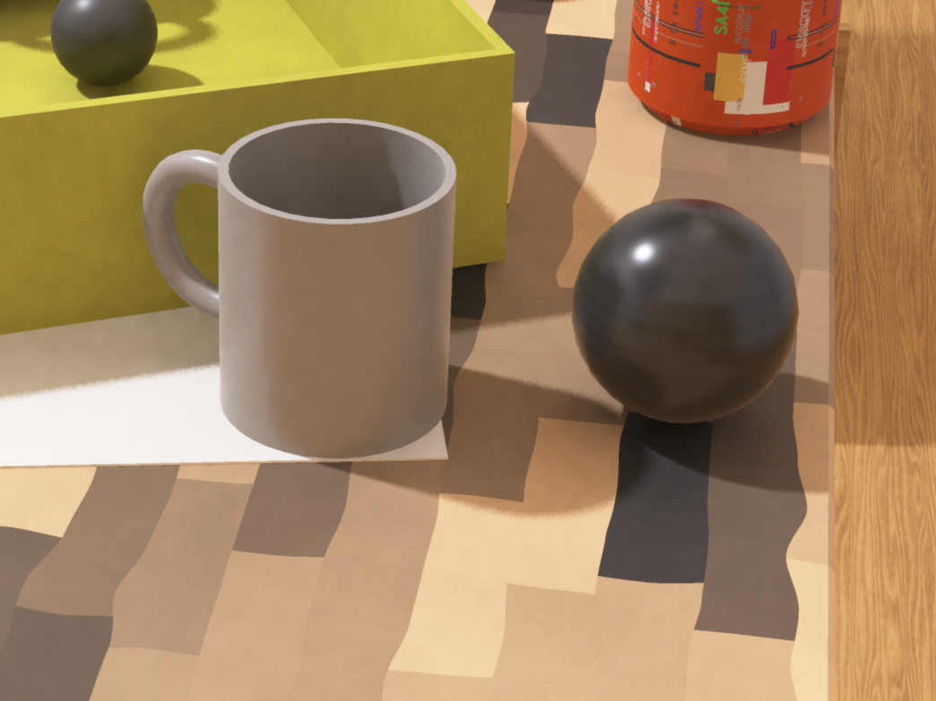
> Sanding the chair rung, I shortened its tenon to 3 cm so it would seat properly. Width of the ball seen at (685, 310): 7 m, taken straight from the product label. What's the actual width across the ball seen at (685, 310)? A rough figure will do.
It looks closer to 7 cm, so I'd double-check that 7 m.
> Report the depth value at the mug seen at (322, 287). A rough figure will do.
74 cm
